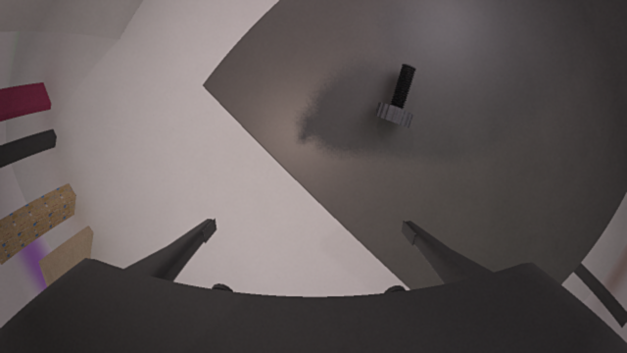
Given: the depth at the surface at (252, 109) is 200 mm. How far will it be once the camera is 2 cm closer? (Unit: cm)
18
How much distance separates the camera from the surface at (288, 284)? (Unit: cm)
102.2
